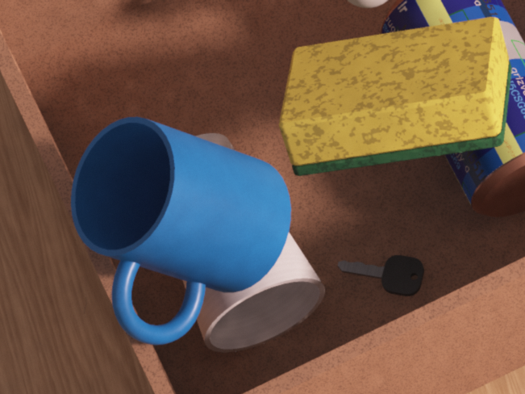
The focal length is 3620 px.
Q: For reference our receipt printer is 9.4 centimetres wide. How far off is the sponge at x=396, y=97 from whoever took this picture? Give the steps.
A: True span ≈ 12.2 cm
Opposite edges: (280, 115), (510, 79)
Span in the image = √((510 − 280)² + (115 − 79)²) = 233 px
Distance from the camera = focal length × true span ÷ span in the image = 3620 × 12.2 ÷ 233 = 189.5 cm
